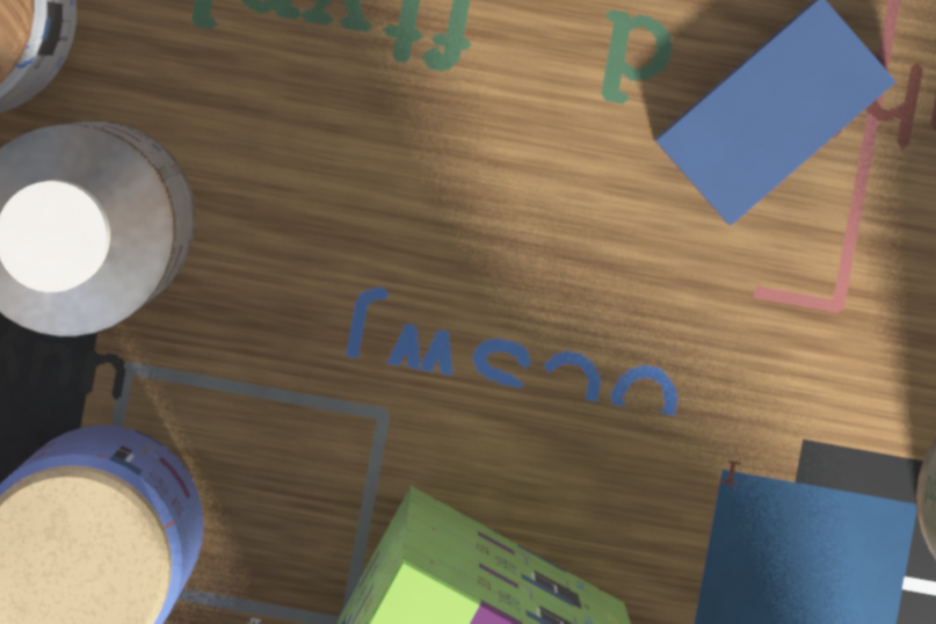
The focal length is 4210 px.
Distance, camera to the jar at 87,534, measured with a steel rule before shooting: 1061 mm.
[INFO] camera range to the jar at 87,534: 1061 mm.
